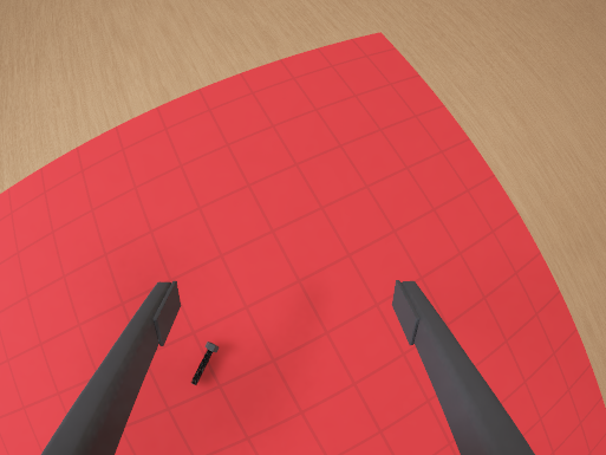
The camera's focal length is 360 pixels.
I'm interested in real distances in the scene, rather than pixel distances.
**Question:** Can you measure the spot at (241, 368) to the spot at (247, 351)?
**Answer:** Roughly 1 centimetre

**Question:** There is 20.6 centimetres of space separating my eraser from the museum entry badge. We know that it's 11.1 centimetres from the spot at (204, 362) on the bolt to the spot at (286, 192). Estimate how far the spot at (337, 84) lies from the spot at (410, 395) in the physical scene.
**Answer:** Roughly 21.6 centimetres

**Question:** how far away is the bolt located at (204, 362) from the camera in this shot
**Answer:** Roughly 17.6 centimetres

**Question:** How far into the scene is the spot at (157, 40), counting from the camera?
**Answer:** Roughly 141.8 centimetres

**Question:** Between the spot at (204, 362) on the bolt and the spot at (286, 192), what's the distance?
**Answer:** 11.1 centimetres

